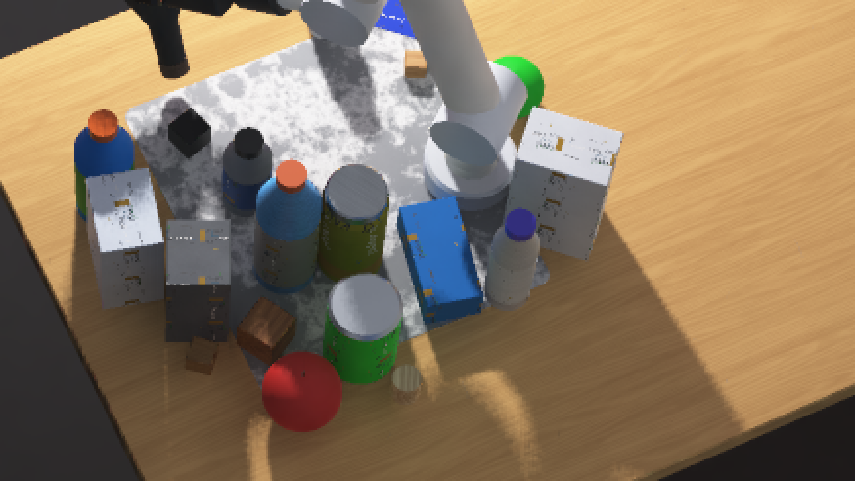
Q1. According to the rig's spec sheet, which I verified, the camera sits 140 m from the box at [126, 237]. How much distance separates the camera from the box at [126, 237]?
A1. I think there's been a mix-up: it looks like 3.2 m, not 140 m.

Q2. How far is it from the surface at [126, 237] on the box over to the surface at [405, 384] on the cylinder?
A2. 0.31 m

